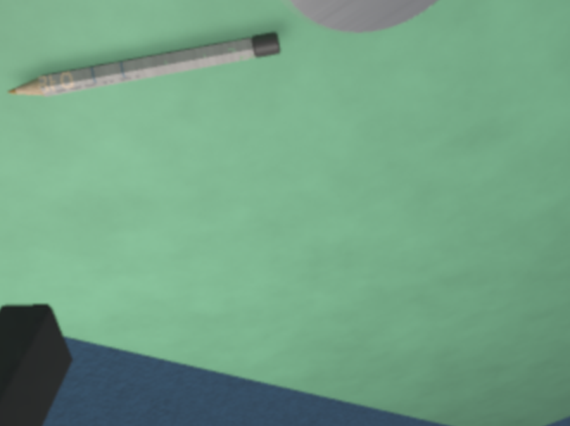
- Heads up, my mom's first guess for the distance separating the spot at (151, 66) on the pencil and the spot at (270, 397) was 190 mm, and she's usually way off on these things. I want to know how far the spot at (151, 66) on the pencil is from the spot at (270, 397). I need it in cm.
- It's about 240.2 centimeters.
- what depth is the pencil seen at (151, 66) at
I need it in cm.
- Estimated at 28.9 centimeters.
